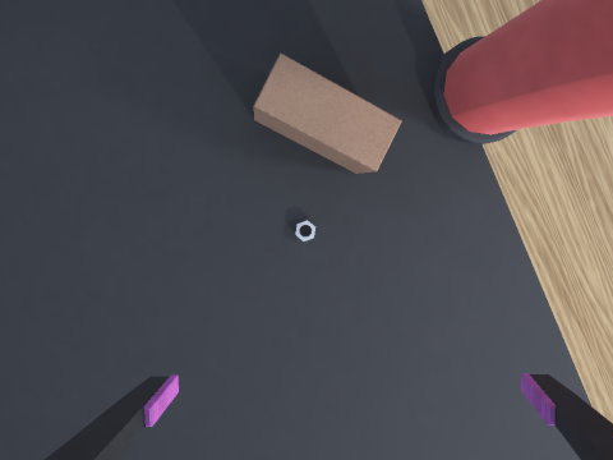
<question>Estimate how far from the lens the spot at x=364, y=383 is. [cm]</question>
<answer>46.1 centimetres</answer>
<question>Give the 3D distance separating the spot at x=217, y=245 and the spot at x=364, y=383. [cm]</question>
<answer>18 centimetres</answer>
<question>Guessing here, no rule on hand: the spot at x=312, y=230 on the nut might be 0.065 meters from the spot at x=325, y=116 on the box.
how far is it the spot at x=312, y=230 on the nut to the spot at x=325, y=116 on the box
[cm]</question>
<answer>11.2 centimetres</answer>
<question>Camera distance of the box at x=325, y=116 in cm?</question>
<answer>35.6 centimetres</answer>
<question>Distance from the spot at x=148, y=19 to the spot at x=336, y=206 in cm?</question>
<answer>21.1 centimetres</answer>
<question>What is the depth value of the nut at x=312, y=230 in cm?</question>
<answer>43.5 centimetres</answer>
